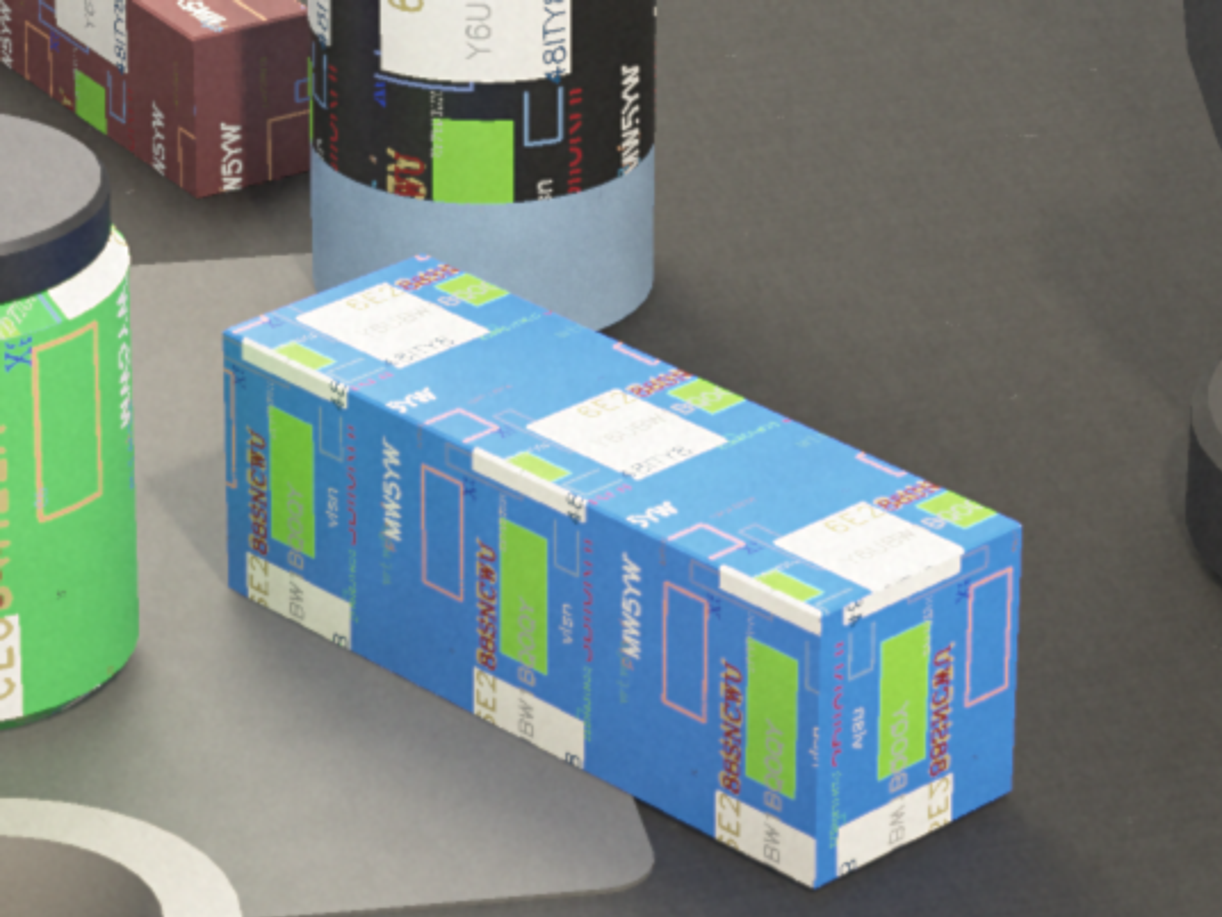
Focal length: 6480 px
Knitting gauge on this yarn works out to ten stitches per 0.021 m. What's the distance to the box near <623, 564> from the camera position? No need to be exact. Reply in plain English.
That's 1.4 m.

